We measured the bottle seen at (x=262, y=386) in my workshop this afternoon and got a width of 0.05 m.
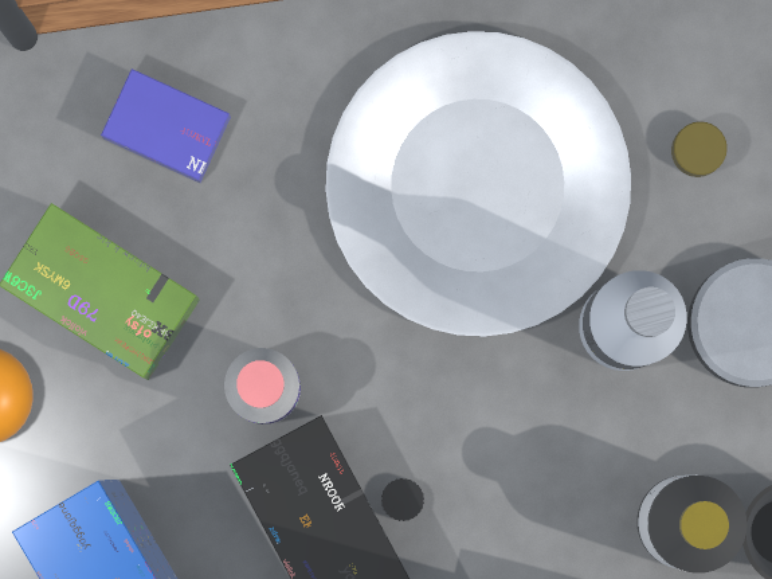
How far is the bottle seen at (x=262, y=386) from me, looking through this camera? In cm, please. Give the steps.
True span ~ 5.0 cm, as given
Endpoints: (230, 402), (295, 370)
Span in the image = sqrt((295 - 230)**2 + (402 - 370)**2) = 72 px
Focal length ~ 3830 px
Distance from the camera = focal length * true span / span in the image = 3830 * 5.0 / 72 = 266.0 cm
